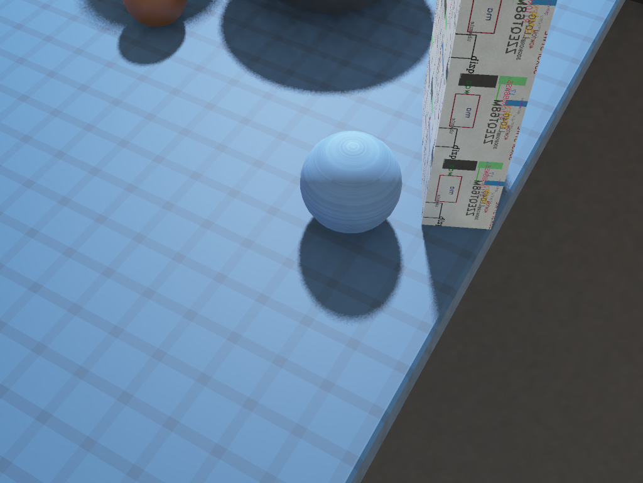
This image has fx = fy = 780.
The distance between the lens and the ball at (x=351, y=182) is 381mm.
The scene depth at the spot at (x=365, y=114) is 477mm.
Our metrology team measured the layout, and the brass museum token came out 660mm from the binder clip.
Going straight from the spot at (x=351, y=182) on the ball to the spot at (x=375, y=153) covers 20mm.
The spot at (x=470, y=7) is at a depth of 314mm.
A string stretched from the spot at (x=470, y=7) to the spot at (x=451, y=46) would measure 23mm.
